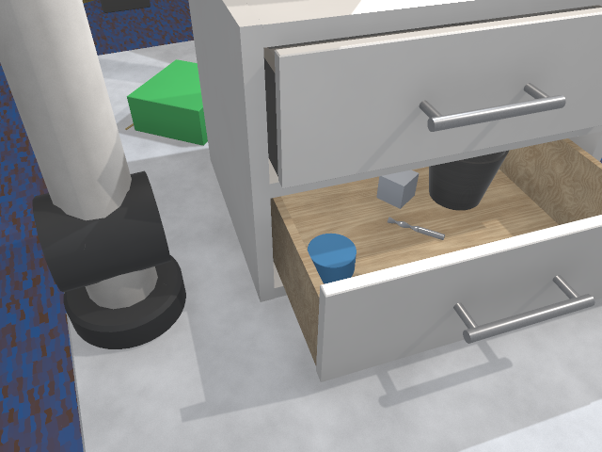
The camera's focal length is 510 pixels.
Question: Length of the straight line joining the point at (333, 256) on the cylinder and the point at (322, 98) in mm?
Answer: 186 millimeters

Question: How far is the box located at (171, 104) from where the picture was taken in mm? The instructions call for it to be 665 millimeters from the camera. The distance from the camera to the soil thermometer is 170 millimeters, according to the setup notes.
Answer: Maybe 718 millimeters.

